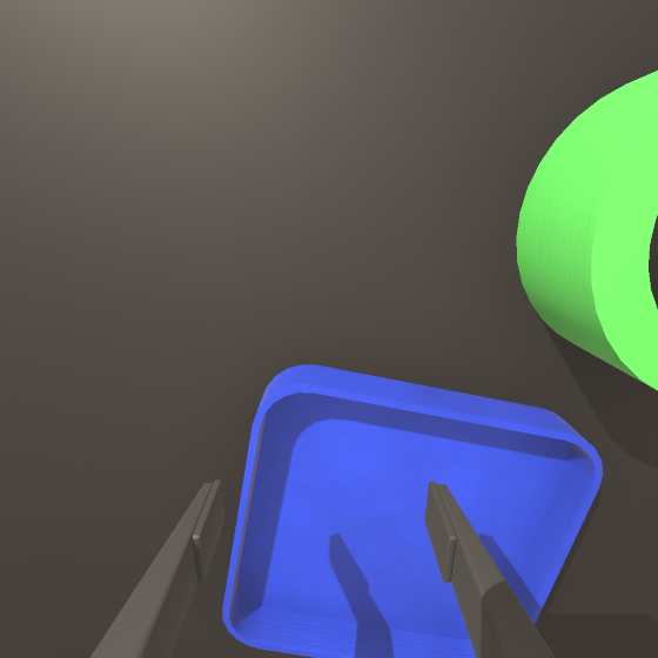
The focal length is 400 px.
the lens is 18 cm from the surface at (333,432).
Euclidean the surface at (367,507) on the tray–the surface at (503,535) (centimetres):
7
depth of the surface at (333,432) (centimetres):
18
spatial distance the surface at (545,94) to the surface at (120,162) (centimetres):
16
